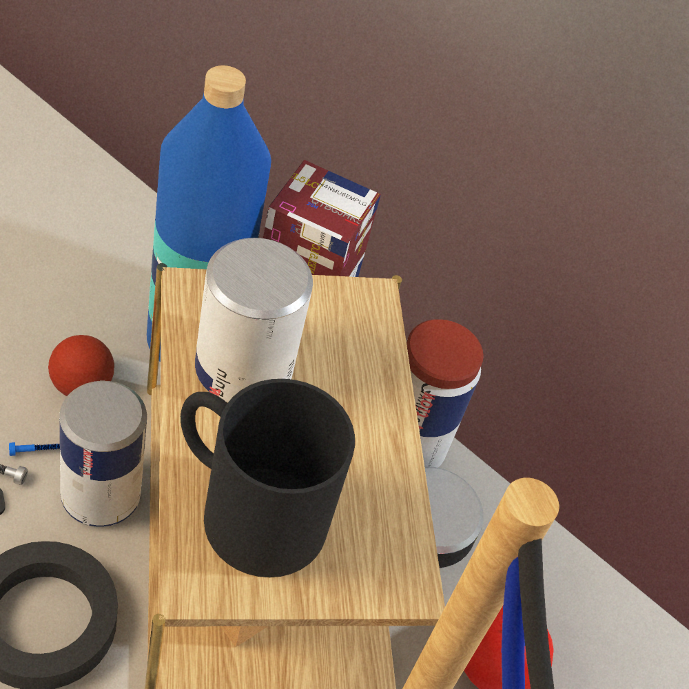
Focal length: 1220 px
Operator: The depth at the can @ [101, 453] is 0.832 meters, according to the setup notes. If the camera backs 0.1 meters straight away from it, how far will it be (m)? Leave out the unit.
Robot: 0.932
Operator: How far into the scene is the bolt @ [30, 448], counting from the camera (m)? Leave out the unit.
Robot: 0.937
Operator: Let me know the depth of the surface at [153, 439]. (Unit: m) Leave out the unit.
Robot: 0.958
